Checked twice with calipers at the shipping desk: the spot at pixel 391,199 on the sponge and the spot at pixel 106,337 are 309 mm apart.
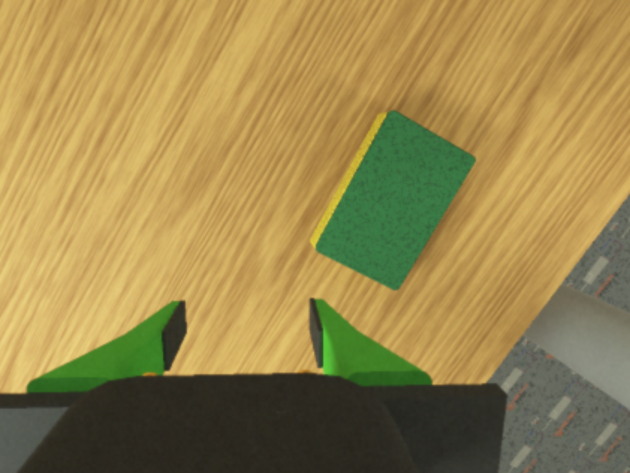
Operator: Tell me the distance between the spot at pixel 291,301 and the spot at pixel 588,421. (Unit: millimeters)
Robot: 2287
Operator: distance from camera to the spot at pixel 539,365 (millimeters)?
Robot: 2008
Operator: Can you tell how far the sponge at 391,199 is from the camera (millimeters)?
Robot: 385
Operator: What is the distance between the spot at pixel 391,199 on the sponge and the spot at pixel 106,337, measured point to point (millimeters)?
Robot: 309
